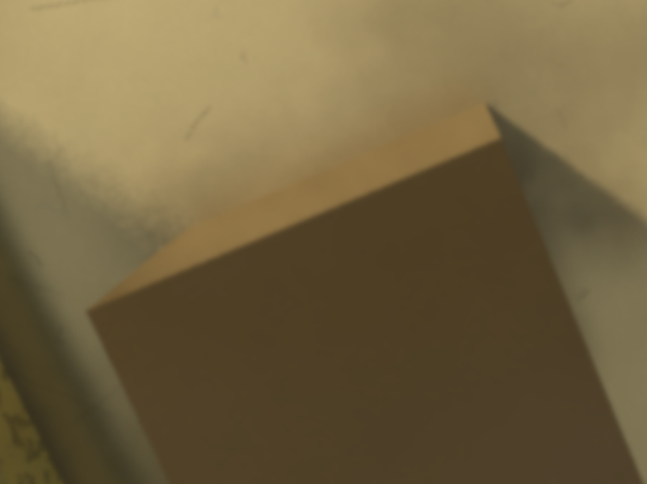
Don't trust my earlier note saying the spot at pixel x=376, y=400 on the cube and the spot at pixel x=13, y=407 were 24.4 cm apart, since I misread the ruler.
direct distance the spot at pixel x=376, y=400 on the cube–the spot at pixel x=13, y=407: 7.8 cm
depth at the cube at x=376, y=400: 12.9 cm
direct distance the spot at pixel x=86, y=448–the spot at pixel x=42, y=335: 2 cm
